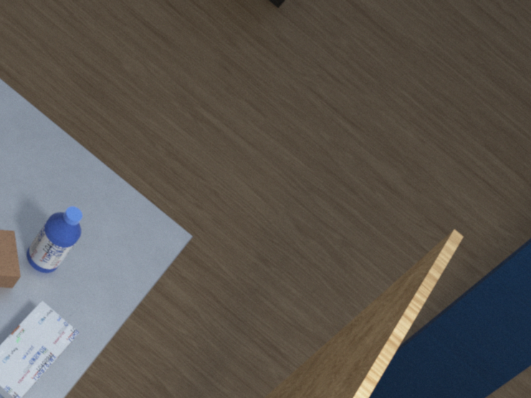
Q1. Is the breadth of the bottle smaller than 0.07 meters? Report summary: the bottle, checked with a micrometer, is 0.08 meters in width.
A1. No

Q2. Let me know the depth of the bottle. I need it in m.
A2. 3.26 meters

